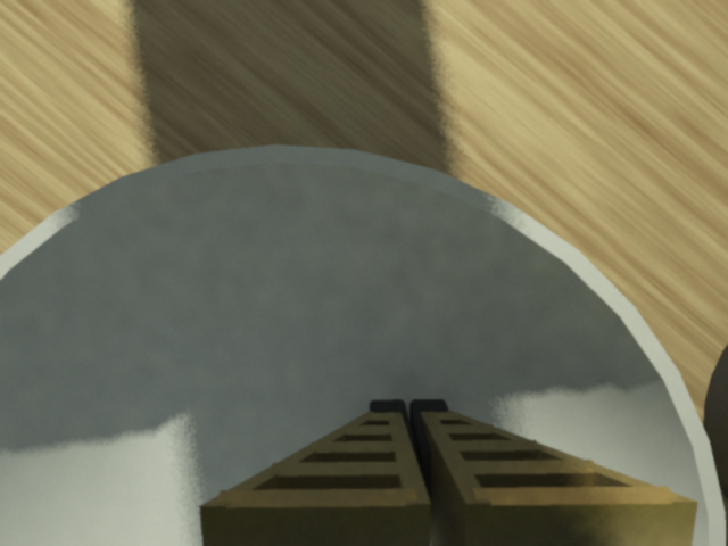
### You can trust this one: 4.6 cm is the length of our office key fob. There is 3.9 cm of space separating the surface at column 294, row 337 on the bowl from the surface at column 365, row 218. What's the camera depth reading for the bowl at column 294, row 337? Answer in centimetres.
10.3

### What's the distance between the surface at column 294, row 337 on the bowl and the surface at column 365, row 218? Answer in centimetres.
3.9

